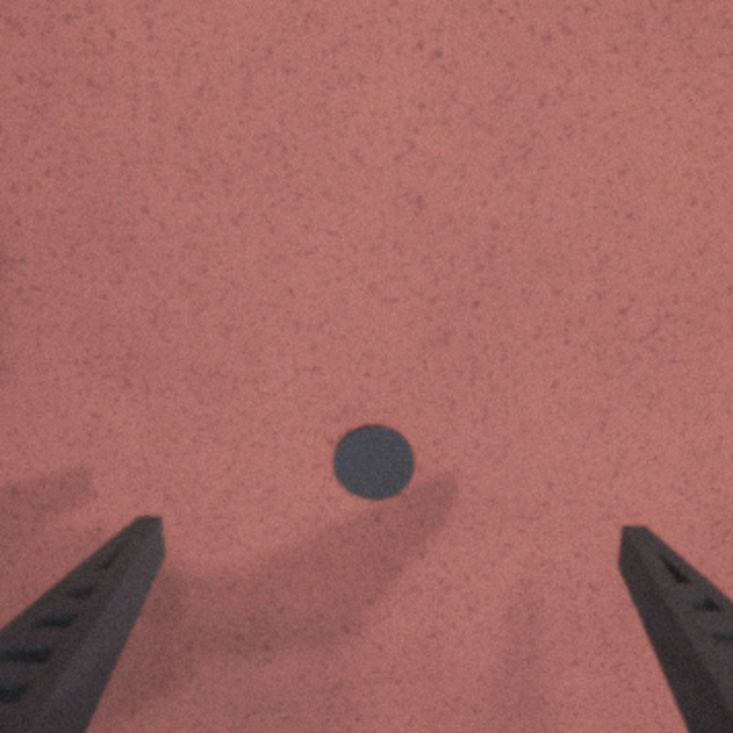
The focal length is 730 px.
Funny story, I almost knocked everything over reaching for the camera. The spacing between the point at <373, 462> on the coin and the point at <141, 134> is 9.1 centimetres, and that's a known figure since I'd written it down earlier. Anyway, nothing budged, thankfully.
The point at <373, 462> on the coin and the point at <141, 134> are 9.1 centimetres apart.
